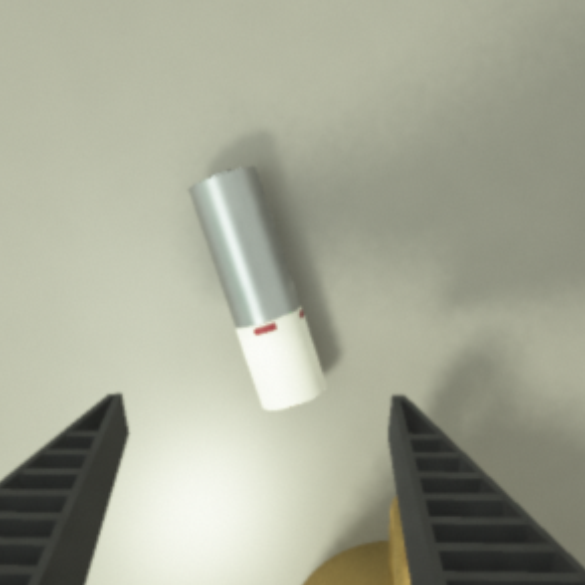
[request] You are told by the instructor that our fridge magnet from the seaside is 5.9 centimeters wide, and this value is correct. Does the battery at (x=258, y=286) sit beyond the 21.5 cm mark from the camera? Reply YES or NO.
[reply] NO.
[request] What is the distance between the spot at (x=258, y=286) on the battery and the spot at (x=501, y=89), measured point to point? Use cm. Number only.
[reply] 8.9
